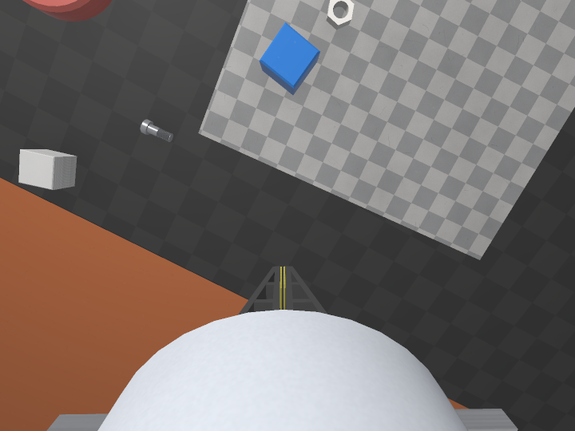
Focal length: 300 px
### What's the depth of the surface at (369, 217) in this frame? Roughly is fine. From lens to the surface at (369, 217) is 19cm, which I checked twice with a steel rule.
19cm

